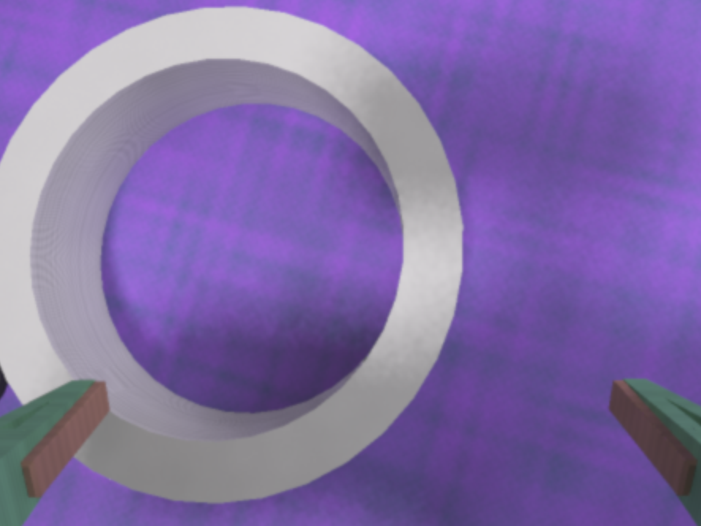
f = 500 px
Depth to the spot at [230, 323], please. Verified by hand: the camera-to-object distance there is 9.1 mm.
Roughly 123 mm. The 9.1 mm figure must have the wrong number or unit.

